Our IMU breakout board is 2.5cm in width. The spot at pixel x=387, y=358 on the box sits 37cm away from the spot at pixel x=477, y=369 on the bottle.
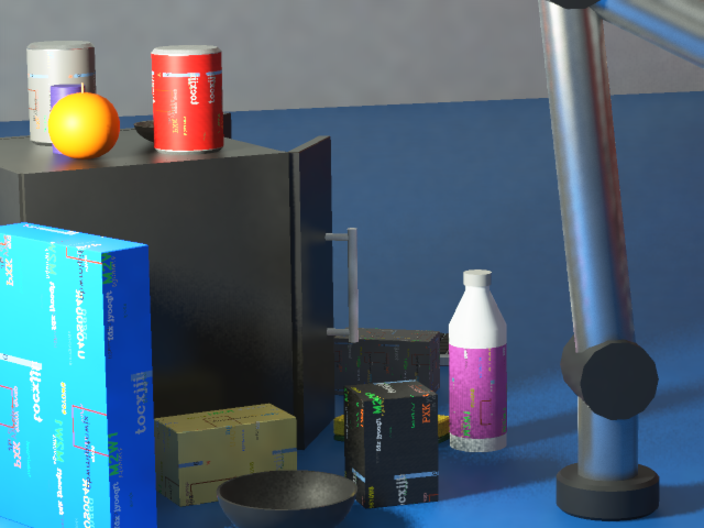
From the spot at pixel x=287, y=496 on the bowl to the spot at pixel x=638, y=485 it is 47cm.
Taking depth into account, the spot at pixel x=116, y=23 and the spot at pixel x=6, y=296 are 484cm apart.
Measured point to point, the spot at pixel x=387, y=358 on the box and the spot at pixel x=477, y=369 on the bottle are 37cm apart.
